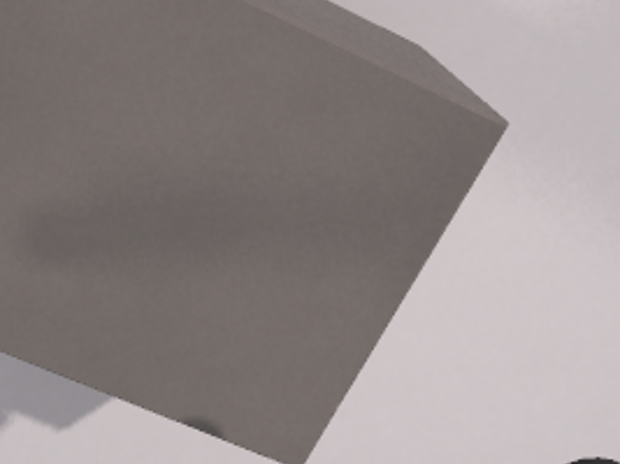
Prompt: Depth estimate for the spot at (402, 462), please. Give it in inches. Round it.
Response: Approximately 10 in.

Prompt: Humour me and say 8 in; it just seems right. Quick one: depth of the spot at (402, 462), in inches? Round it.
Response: Roughly 10 in from the viewpoint.

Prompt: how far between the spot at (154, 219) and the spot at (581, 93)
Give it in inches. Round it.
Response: 6 in

